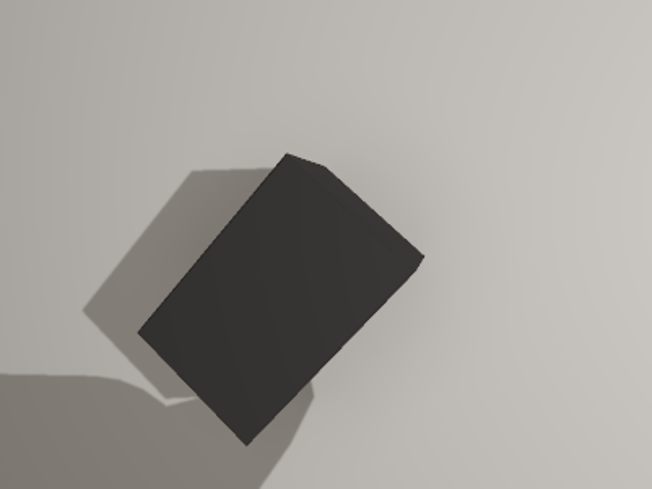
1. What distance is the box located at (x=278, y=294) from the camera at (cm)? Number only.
16
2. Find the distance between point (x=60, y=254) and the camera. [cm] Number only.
23.3
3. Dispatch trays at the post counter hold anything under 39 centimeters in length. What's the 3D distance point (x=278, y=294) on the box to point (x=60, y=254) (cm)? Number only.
12.2
